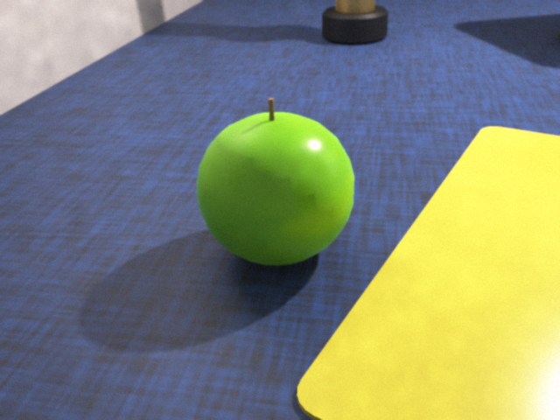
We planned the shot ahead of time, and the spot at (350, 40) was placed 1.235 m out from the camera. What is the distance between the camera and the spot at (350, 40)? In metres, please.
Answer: 1.235 m
